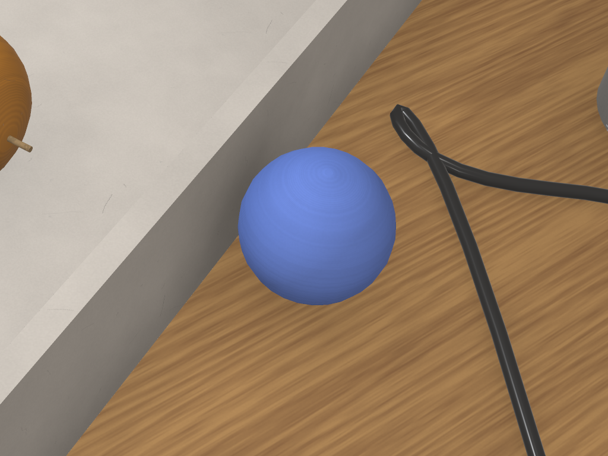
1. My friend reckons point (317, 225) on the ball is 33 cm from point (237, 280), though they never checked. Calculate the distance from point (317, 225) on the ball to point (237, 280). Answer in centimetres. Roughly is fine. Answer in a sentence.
The straight-line distance between point (317, 225) on the ball and point (237, 280) is 6 cm.
